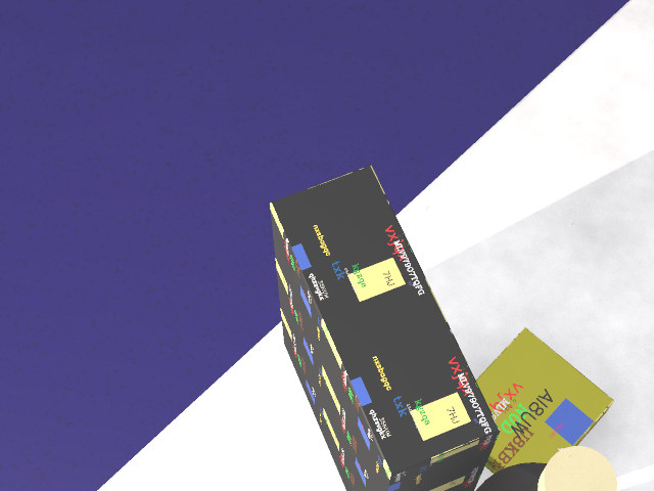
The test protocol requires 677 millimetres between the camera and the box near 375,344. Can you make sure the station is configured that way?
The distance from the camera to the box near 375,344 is 625 millimetres.
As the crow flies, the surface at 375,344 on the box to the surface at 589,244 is 312 millimetres.
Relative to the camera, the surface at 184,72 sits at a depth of 1727 millimetres.
